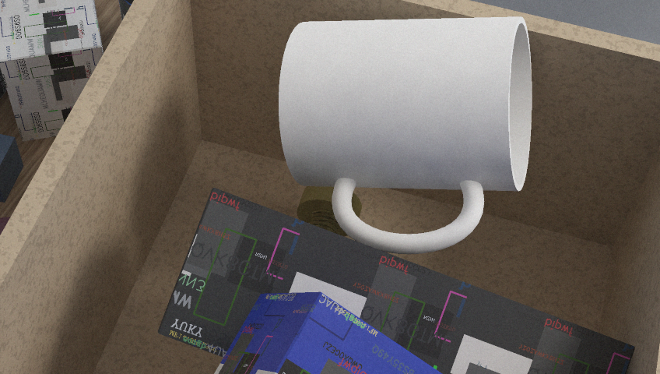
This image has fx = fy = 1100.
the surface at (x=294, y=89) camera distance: 53.9cm.
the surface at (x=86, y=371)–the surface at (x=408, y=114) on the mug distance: 24.2cm.
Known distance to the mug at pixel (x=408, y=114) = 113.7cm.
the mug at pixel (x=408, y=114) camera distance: 113.7cm.
